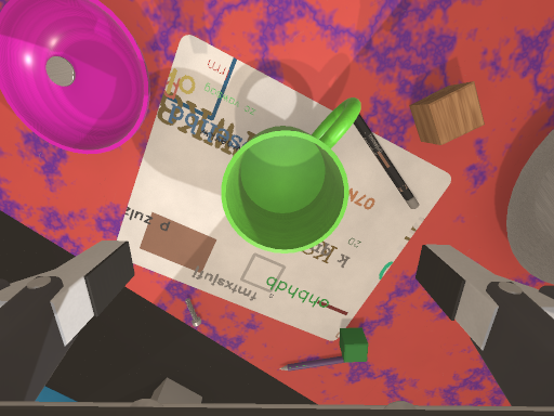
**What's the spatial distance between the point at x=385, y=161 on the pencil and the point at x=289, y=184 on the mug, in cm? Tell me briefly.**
Approximately 8.6 cm.

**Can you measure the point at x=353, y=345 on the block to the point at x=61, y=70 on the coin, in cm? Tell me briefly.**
It's about 35.9 cm.

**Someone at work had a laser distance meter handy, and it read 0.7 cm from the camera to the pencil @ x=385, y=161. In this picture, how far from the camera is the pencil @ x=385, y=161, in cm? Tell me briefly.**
0.7 cm can't be right. It looks like about 22.9 cm.

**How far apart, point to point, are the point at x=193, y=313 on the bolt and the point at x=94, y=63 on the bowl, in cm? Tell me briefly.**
24.6 cm

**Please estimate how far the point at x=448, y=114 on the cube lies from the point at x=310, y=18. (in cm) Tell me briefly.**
About 12.6 cm apart.

